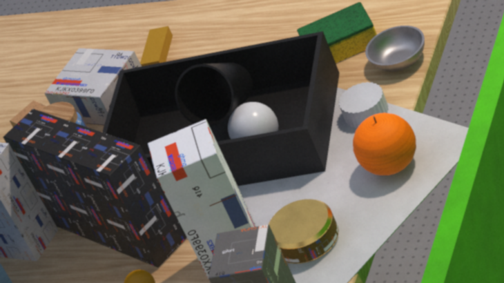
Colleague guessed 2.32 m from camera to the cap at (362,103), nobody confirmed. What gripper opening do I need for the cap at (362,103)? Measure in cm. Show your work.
Depth ≈ 225.4 cm
Endpoints: (343, 113), (382, 92)
Apparent span = sqrt((382 - 343)^2 + (113 - 92)^2) = 44 px
Focal length ≈ 1720 px
Real span = depth * apparent span / focal length = 225.4 * 44 / 1720 = 5.8 cm
